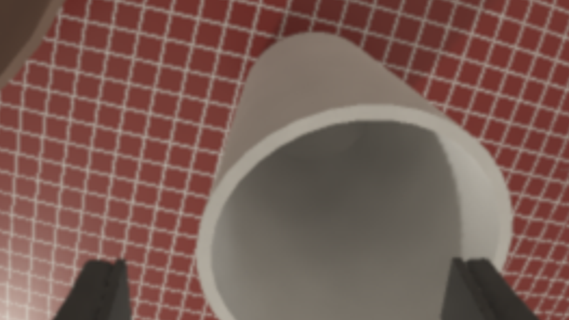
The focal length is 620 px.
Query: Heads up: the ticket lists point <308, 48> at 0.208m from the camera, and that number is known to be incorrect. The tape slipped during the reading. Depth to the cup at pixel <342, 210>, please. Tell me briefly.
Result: Somewhere near 0.196m.
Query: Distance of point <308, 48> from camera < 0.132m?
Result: no
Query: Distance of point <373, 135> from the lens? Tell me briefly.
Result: Maybe 0.213m.
